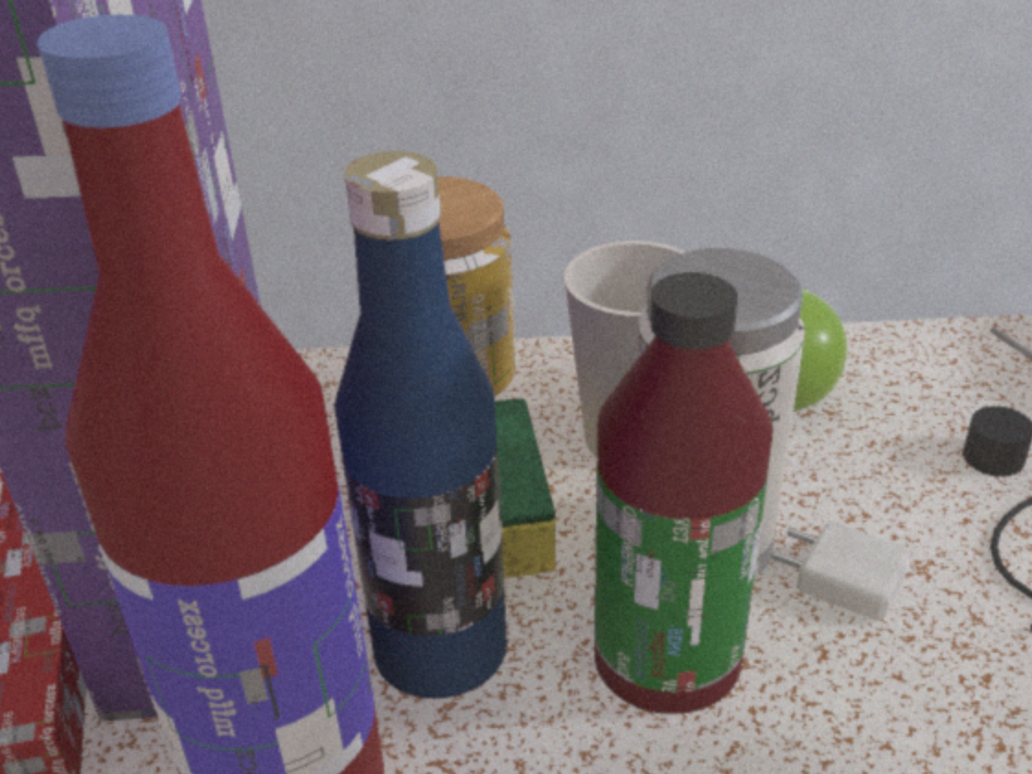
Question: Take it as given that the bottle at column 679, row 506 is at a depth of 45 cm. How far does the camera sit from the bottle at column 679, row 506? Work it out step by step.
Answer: Distance from the camera = 45.0 cm (as stated)
There's nothing to calculate: the depth is 45.0 cm.
